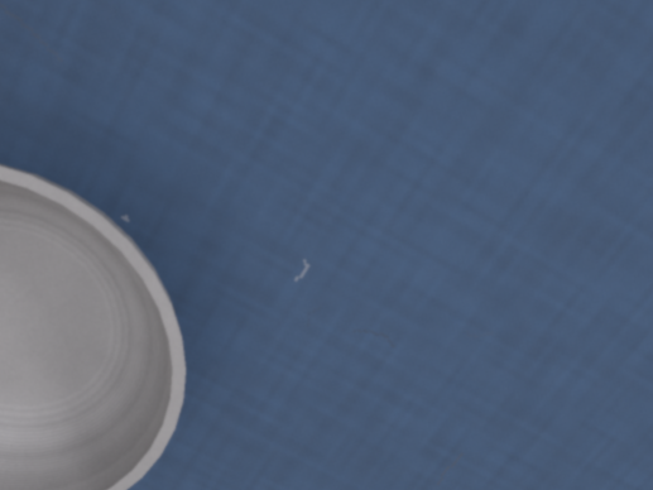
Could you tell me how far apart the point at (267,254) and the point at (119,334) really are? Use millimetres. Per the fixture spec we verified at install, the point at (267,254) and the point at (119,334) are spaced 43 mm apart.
43 mm
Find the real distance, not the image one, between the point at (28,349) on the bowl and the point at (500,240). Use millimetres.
approximately 124 mm
